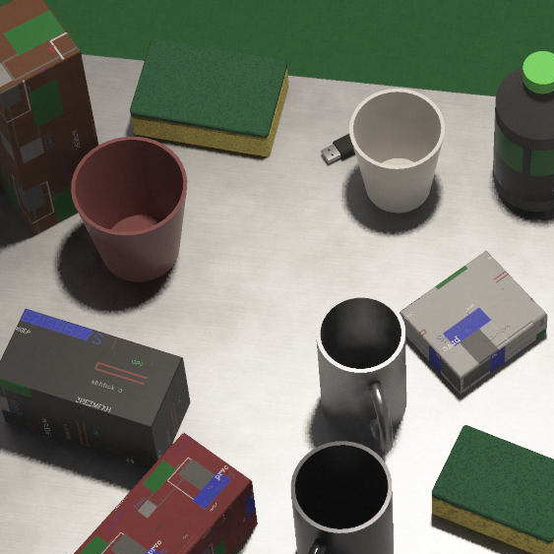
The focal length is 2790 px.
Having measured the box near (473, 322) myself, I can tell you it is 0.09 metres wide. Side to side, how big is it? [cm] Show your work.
Actual span = 9.0 cm (as stated)
Answer: 9.0 cm
